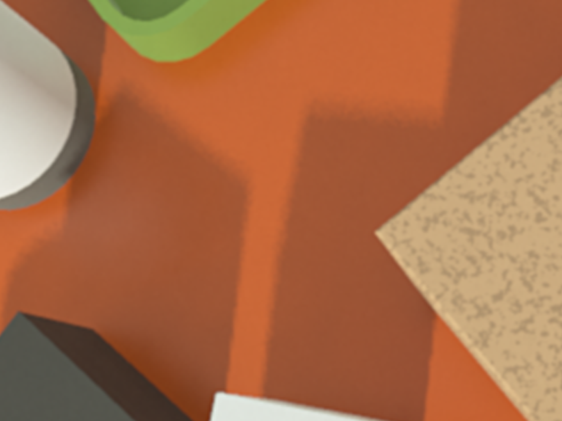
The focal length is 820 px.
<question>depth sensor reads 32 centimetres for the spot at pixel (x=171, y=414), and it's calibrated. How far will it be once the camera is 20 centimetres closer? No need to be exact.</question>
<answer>It works out to 12 centimetres.</answer>
